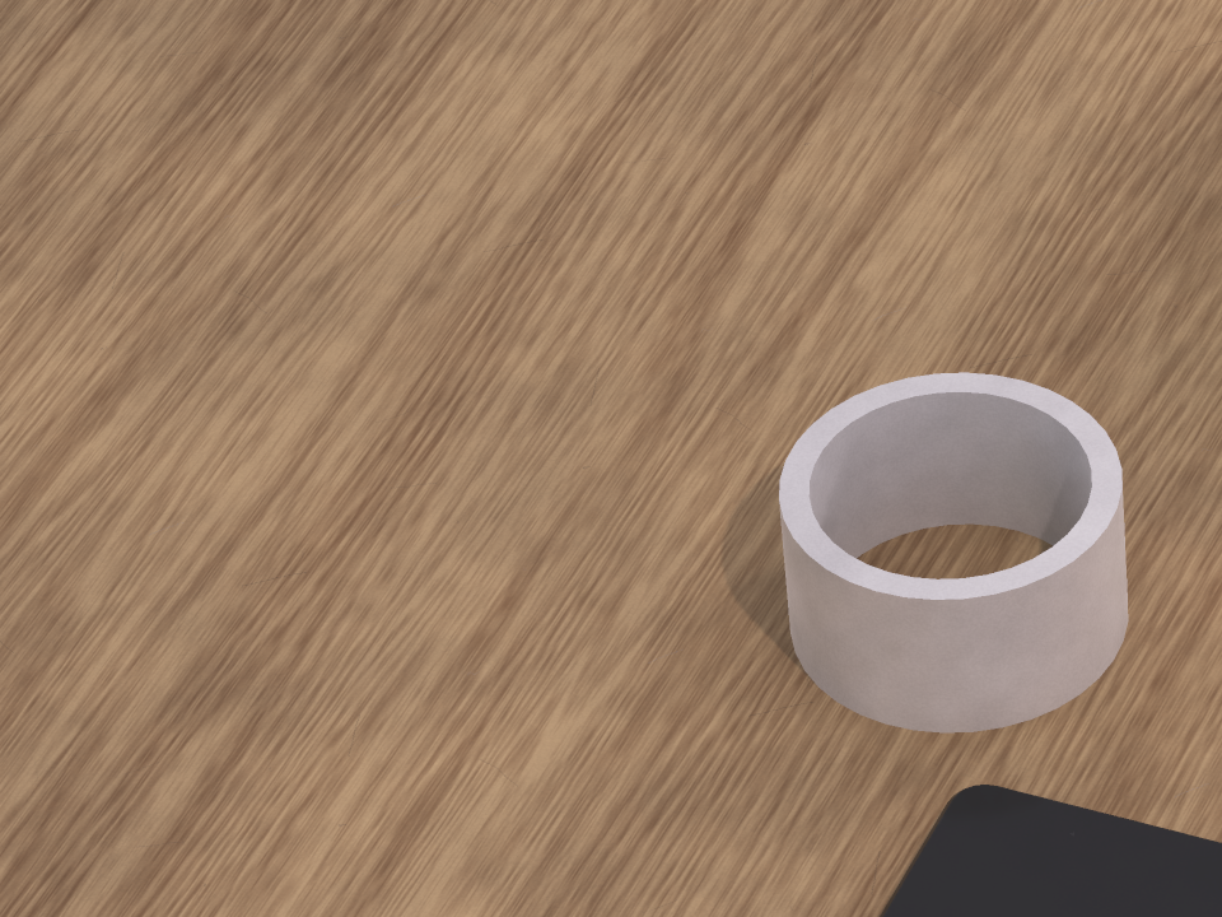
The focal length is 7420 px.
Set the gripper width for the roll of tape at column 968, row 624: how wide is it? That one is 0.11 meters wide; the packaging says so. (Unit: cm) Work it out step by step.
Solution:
True span = 11.0 cm, as given
So the width is 11.0 cm.
